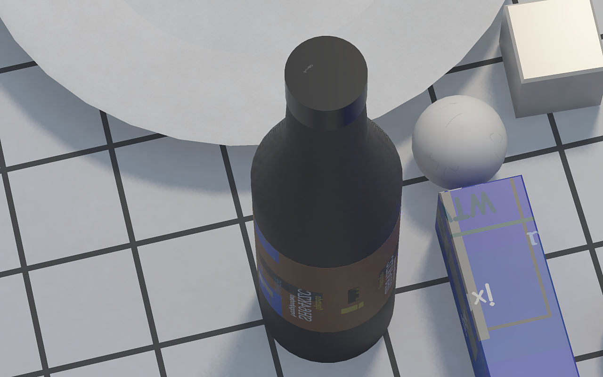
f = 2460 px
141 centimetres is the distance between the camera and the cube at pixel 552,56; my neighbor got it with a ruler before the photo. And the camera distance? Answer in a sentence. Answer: You said it's 141 centimetres.
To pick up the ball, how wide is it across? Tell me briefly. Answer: 5.4 centimetres
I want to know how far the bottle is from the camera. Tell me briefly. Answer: 121 centimetres from the camera.
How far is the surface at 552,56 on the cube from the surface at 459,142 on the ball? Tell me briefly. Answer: Straight line: 7.7 centimetres.
